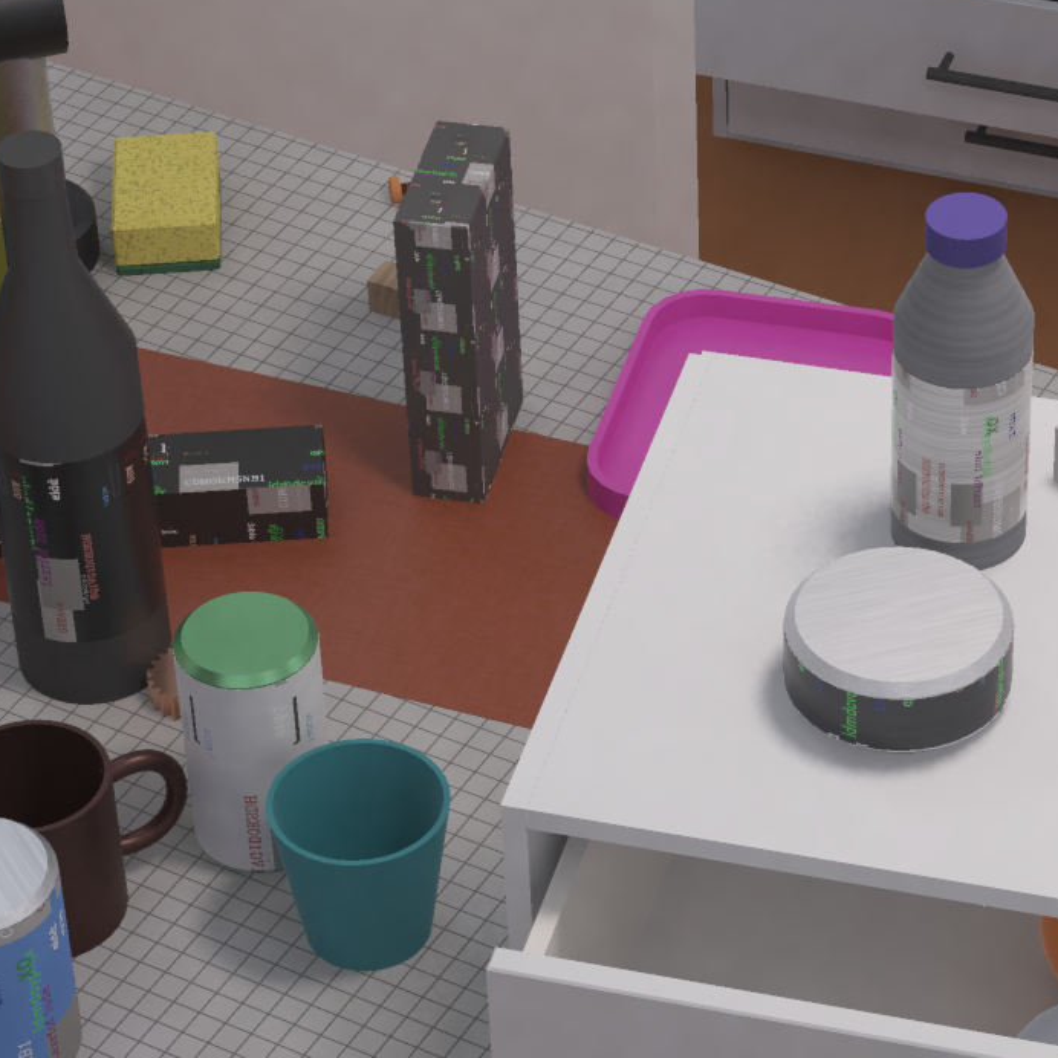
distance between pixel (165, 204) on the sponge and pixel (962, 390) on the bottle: 0.85 metres.
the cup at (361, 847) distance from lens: 2.07 metres.
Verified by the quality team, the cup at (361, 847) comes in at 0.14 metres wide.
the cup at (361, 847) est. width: 0.14 metres.
